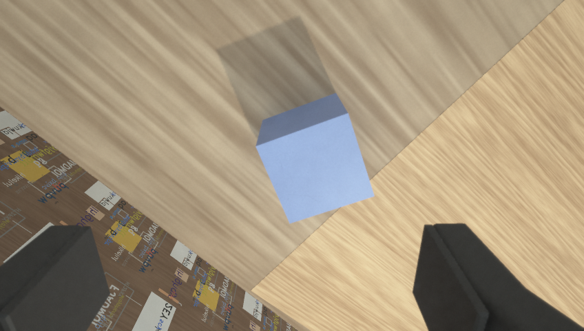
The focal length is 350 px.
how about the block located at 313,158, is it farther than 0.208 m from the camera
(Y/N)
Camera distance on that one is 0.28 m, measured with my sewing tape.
Y
